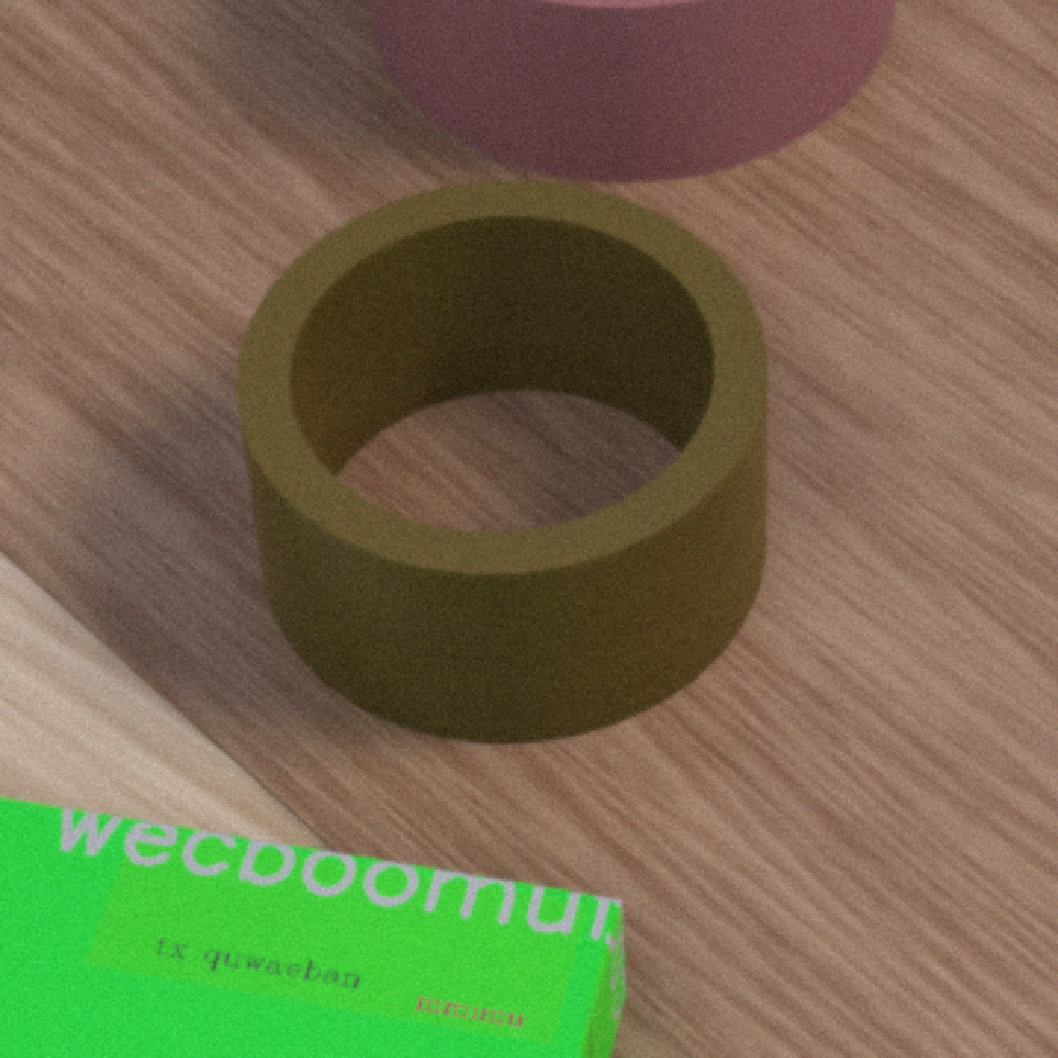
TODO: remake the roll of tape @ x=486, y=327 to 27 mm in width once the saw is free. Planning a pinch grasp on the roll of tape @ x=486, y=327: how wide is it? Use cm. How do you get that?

Distance from the camera ~ 66.4 cm
Endpoints: (247, 461), (766, 461)
Size in the image = 766 - 247 = 519 px
Focal length ~ 3780 px
Real size = distance from the camera * size in the image / focal length = 66.4 * 519 / 3780 = 9.1 cm
